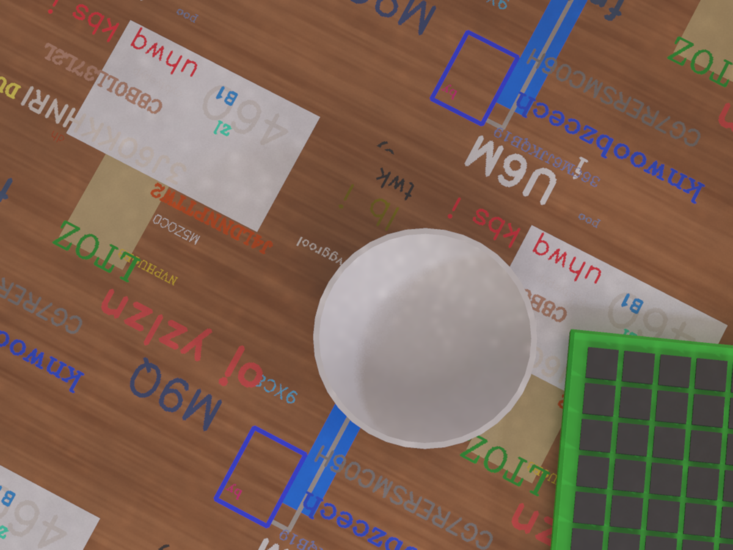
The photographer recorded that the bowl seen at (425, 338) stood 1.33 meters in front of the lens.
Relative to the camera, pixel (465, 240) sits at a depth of 1.31 meters.
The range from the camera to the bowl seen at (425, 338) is 1.33 meters.
